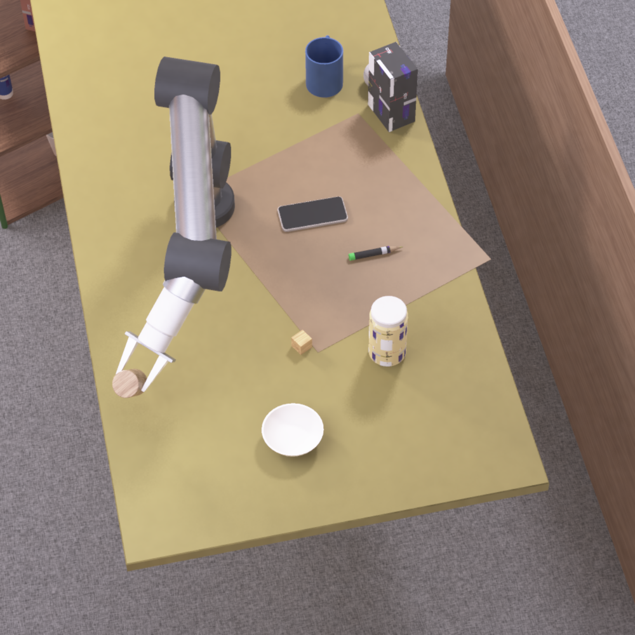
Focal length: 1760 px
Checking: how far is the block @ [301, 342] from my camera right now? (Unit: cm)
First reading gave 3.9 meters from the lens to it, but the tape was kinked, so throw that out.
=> 353 cm from the camera.
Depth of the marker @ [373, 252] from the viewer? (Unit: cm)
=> Depth: 368 cm.
